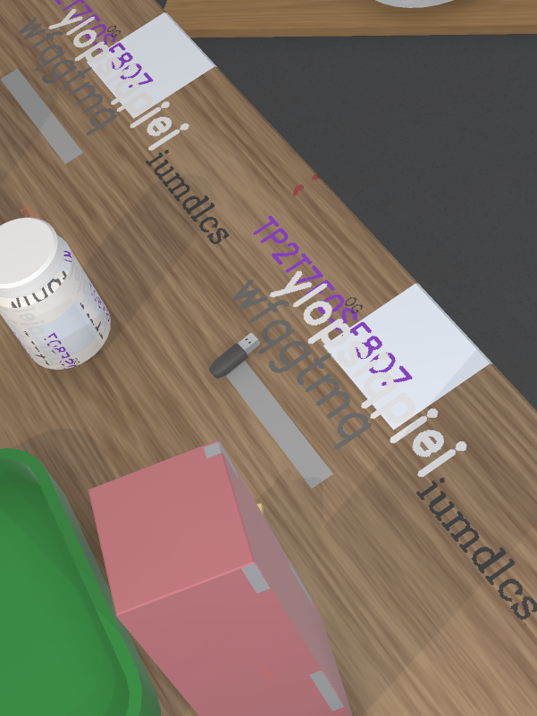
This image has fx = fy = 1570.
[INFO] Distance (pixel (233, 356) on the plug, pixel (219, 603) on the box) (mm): 313
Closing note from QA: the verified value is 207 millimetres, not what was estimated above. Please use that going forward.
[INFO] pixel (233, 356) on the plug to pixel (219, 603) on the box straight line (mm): 207
